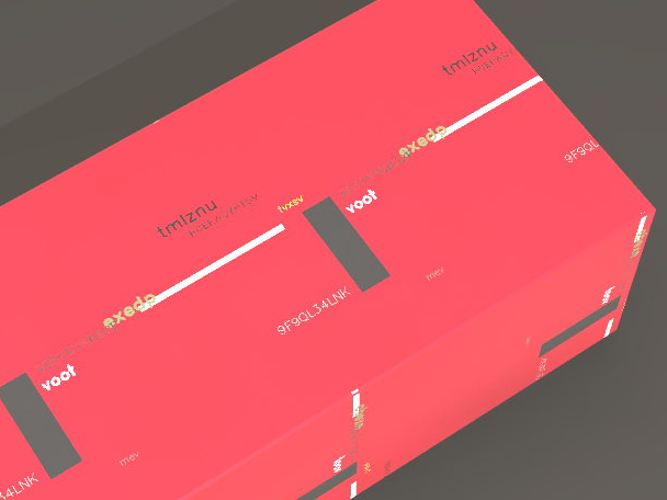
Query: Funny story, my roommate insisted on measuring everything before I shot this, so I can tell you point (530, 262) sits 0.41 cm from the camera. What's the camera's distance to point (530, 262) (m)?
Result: 0.41 cm can't be right. It looks like about 0.415 metres.
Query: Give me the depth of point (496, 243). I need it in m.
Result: 0.417 metres
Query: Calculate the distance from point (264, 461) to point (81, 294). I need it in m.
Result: 0.059 metres
